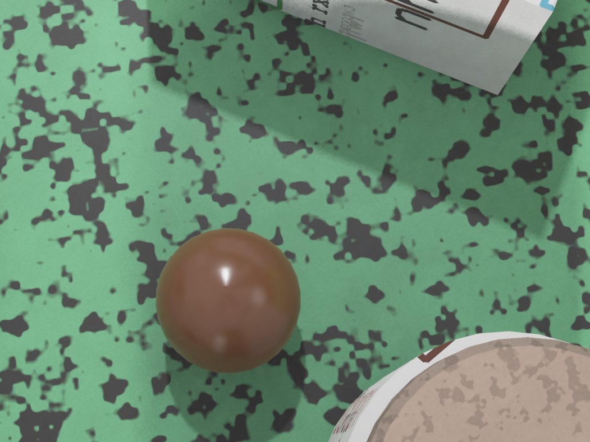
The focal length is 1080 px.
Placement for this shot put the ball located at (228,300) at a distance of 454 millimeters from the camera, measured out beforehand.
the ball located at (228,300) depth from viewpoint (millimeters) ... 454
